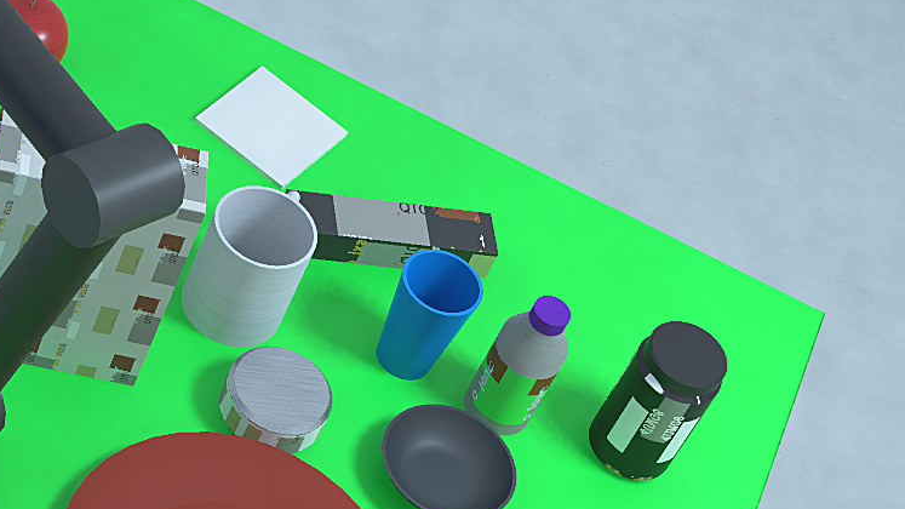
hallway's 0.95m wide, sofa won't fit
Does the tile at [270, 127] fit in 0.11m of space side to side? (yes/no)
Yes.

